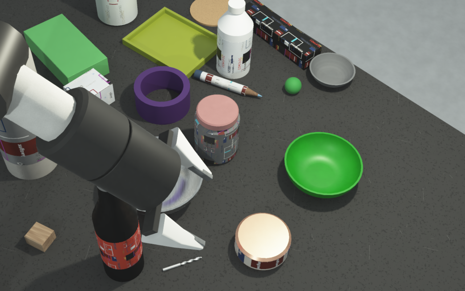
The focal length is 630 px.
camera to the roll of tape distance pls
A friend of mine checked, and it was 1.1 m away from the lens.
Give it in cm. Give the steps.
Depth ≈ 110.0 cm (your figure)
So the depth is 110.0 cm.
